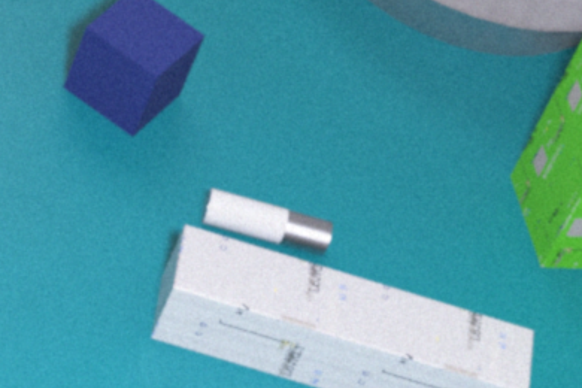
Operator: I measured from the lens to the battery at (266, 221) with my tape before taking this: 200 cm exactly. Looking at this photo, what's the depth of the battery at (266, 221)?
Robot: You said it's 200 cm.
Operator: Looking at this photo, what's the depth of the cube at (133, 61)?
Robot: The depth is 201 cm.
